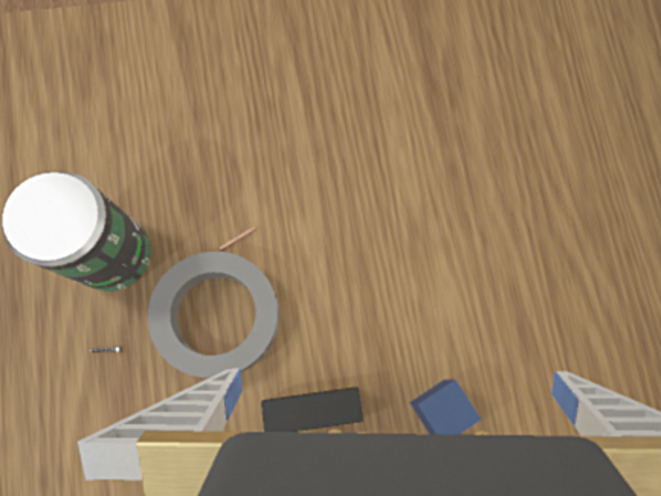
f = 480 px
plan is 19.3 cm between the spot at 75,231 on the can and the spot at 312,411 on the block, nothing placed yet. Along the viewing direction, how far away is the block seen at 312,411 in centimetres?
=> about 40.3 cm
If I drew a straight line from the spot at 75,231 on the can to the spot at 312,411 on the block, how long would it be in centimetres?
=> about 23.2 cm
